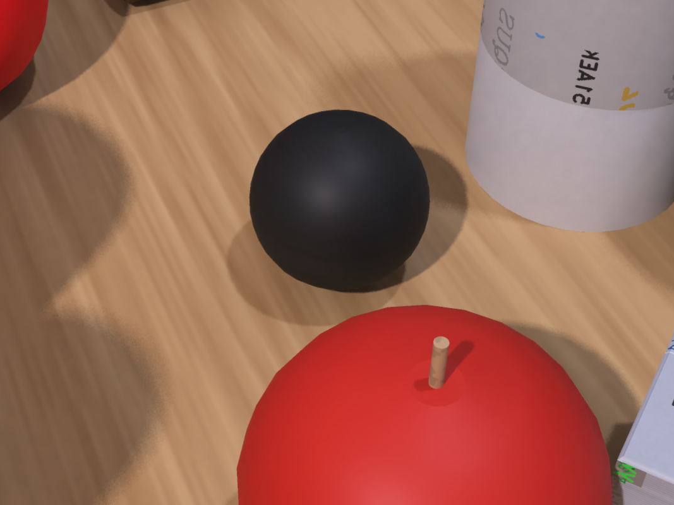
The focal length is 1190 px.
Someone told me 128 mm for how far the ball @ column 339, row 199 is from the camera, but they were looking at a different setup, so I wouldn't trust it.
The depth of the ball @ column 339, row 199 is 262 mm.
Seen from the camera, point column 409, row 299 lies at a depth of 291 mm.
